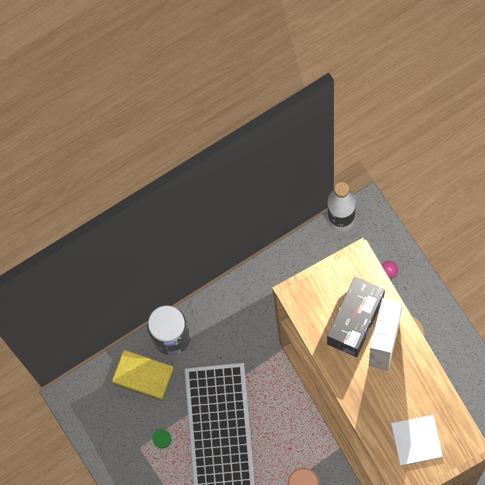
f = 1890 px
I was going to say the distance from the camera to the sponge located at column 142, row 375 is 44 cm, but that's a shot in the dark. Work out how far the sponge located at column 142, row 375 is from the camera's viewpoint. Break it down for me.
True span ~ 11.6 cm
Edges: (118, 366), (168, 383)
Span in the image = sqrt((168 - 118)**2 + (383 - 366)**2) = 53 px
Distance = focal length * true span / span in the image = 1890 * 11.6 / 53 = 413.7 cm
